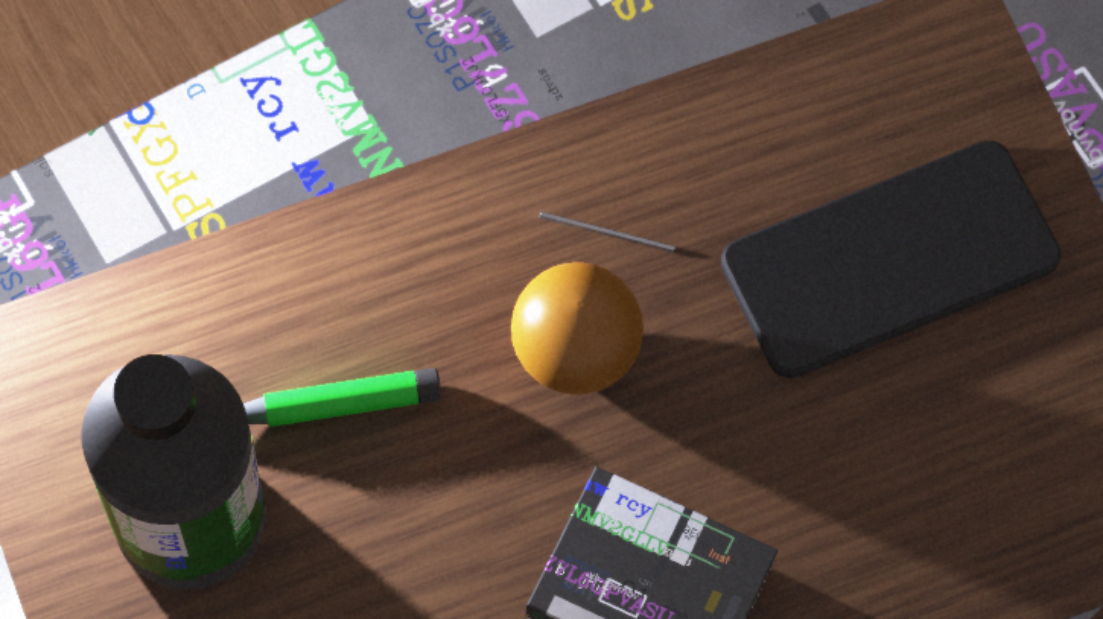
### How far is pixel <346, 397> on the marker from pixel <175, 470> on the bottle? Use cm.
14.7 cm

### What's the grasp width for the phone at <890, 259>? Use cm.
6.8 cm

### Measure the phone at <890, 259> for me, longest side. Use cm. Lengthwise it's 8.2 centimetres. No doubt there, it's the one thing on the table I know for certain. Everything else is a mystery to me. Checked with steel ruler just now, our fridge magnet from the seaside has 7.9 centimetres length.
8.2 cm

